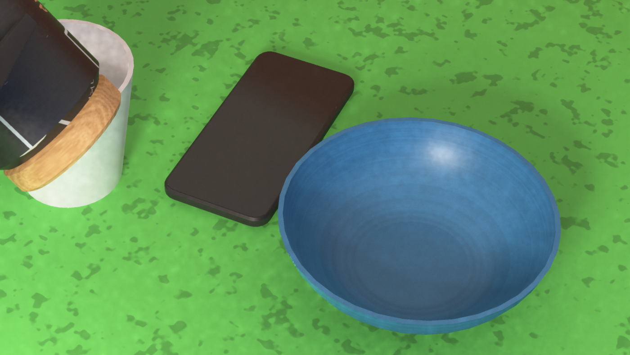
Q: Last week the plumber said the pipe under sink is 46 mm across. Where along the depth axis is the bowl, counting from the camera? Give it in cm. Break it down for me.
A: Actual size ≈ 16.1 cm
Opposite edges: (279, 200), (557, 251)
Size in pixels = √((557 − 279)² + (251 − 200)²) = 283 px
Focal length ≈ 1390 px
Distance from the camera = focal length × actual size ÷ size in pixels = 1390 × 16.1 ÷ 283 = 79.1 cm
